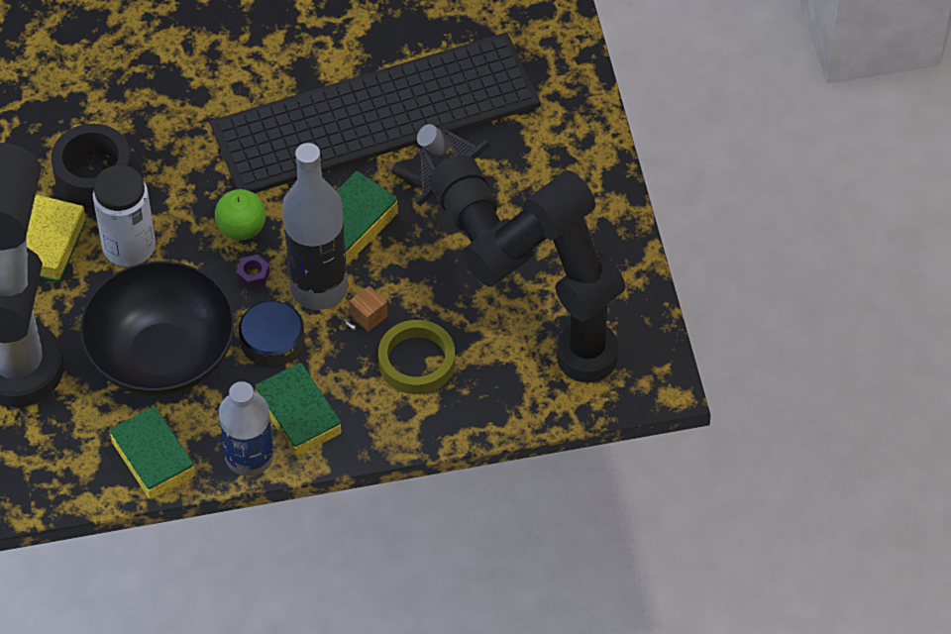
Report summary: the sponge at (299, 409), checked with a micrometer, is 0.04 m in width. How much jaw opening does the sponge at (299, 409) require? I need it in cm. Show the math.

True span = 4.0 cm, as given
Answer: 4.0 cm
